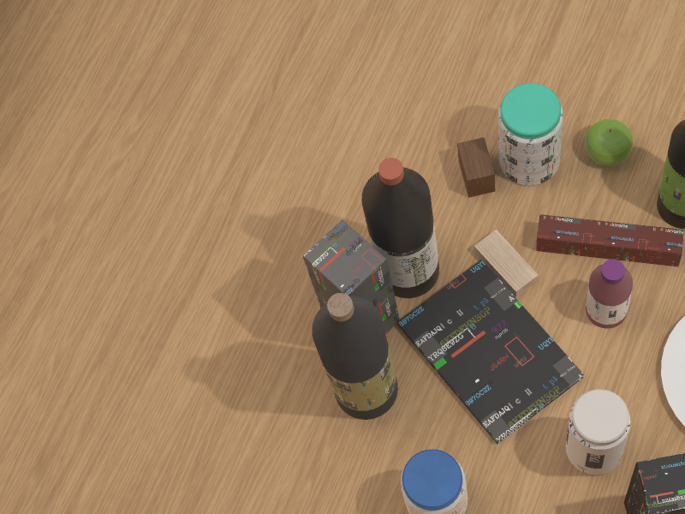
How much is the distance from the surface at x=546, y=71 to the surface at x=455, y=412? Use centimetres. approx. 55 centimeters
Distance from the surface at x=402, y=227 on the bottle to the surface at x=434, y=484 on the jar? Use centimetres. approx. 32 centimeters
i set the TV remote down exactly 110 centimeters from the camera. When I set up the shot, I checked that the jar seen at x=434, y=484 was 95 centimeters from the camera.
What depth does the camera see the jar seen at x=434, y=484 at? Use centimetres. 95 centimeters
